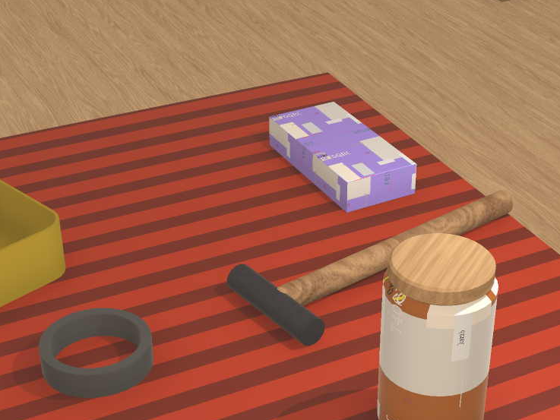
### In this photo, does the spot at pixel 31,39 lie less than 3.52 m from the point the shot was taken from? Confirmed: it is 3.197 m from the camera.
Yep

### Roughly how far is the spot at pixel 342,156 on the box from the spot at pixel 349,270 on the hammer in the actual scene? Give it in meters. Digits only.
0.162

